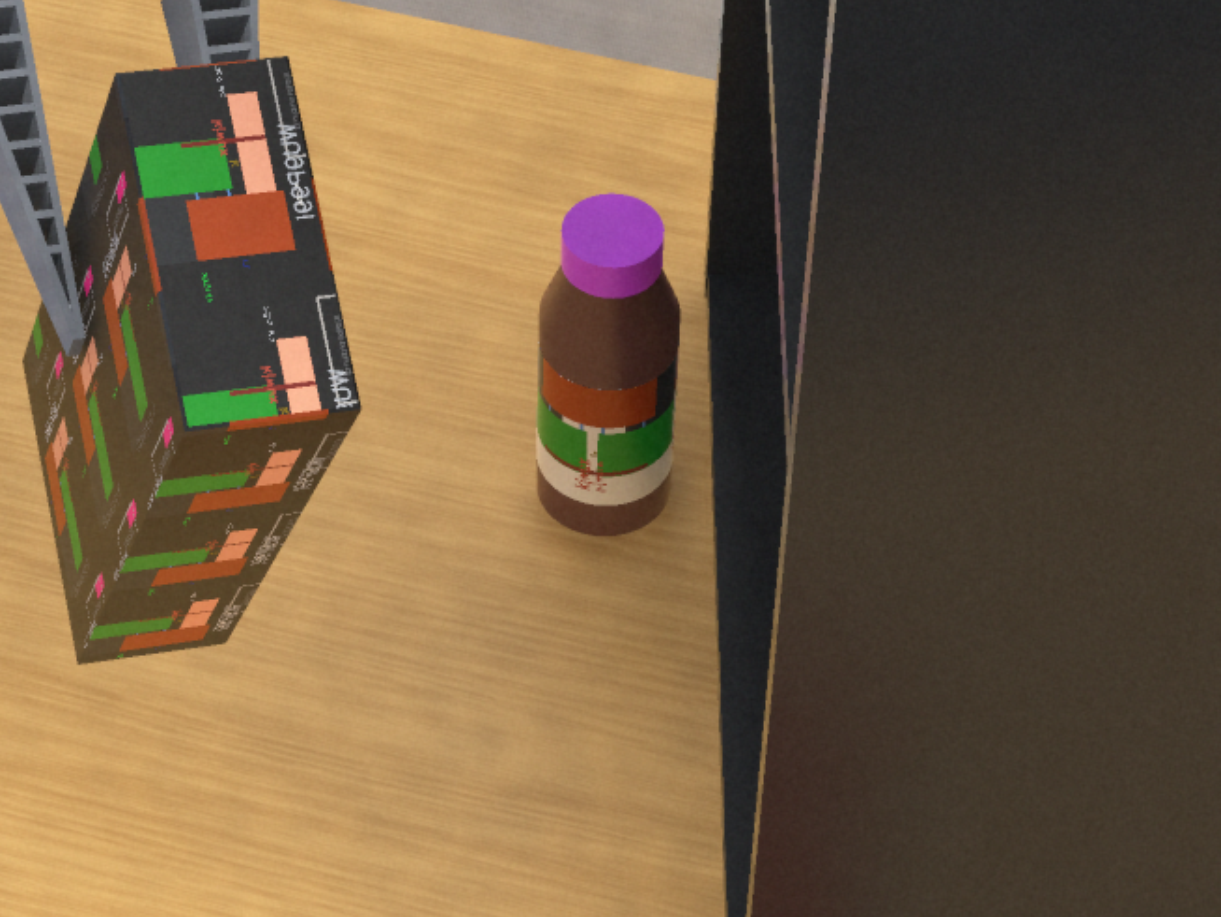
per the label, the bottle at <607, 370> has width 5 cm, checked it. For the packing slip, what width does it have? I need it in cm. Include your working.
Actual size ≈ 5.0 cm, as given
Answer: 5.0 cm
